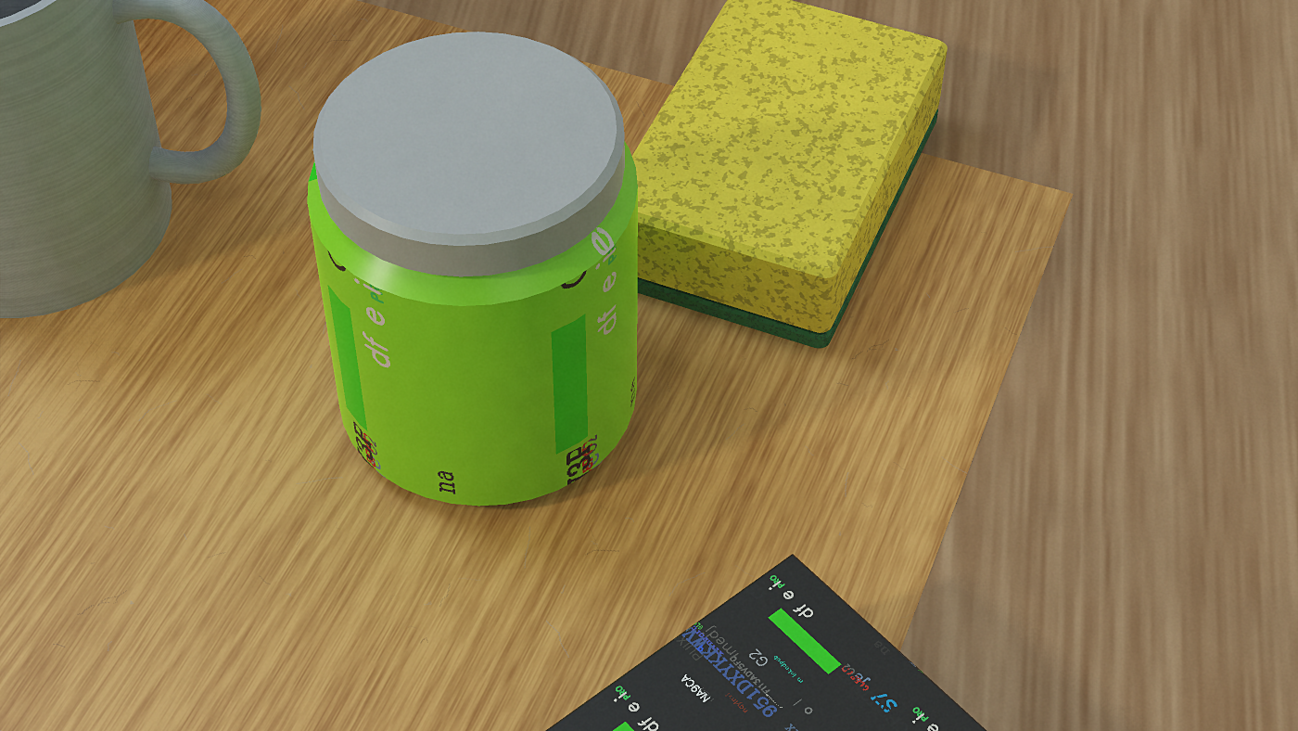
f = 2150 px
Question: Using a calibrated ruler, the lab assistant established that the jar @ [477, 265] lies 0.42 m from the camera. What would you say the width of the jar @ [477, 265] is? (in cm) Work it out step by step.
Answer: Distance from the camera ~ 42.0 cm, as given
Edge pixels: (318, 268), (637, 268)
Apparent span = 637 - 318 = 319 px
True span = distance from the camera * apparent span / focal length = 42.0 * 319 / 2150 = 6.2 cm
